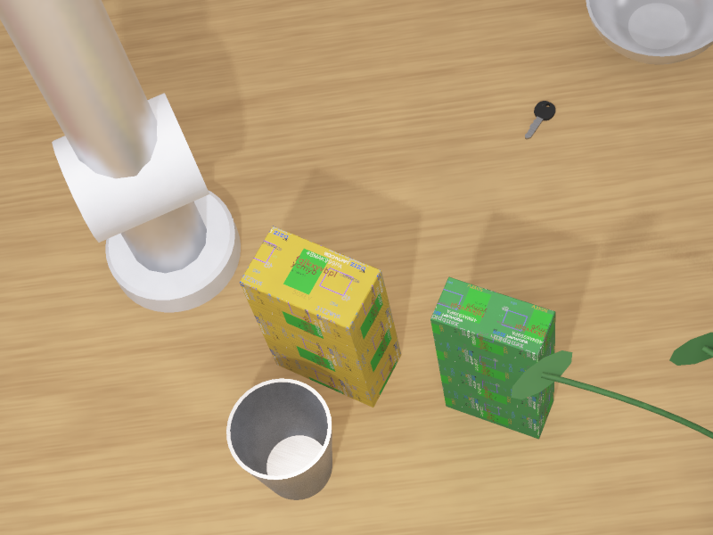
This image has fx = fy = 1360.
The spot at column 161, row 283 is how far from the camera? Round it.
about 124 centimeters
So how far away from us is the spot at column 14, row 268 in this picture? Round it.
about 131 centimeters
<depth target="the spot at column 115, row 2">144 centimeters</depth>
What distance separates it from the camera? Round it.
144 centimeters
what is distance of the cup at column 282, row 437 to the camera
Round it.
about 119 centimeters
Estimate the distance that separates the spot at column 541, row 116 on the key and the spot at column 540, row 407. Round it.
about 33 centimeters
